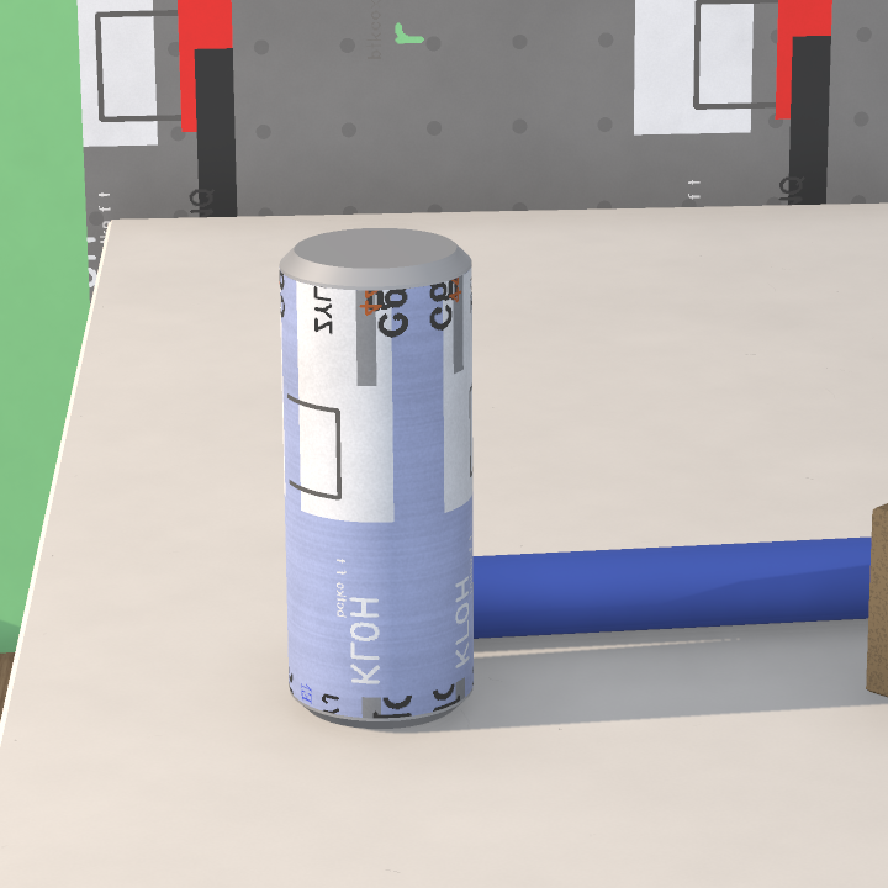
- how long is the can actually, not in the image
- 5.5 inches
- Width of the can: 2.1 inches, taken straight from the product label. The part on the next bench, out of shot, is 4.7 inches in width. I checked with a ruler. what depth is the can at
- 35.4 inches
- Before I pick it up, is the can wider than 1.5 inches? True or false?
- True
